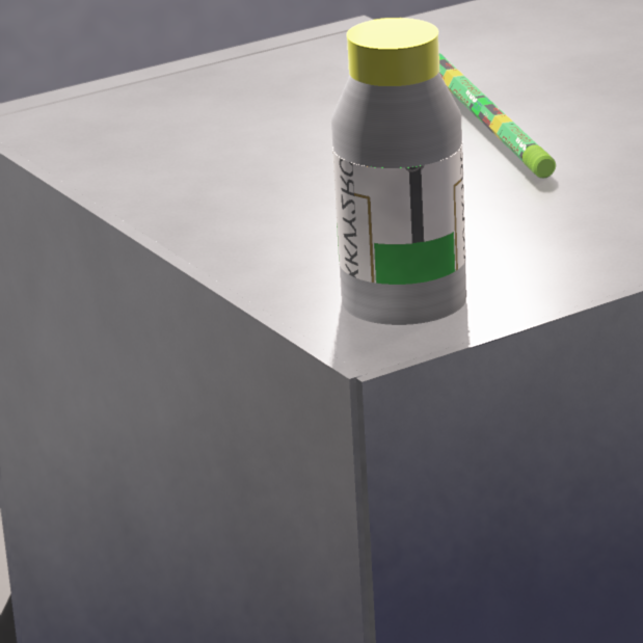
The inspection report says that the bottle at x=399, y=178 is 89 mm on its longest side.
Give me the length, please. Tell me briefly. 89 mm end to end.
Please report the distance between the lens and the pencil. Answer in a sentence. It's 925 mm away.
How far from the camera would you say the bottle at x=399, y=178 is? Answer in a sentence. That's 775 mm.
